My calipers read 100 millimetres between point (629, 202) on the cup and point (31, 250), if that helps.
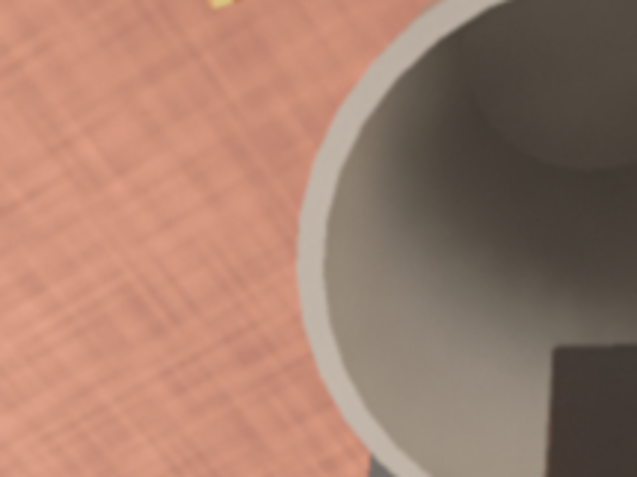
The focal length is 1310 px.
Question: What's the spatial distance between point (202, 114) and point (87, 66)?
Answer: 19 millimetres

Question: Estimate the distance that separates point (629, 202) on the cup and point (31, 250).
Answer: It comes to 100 millimetres.

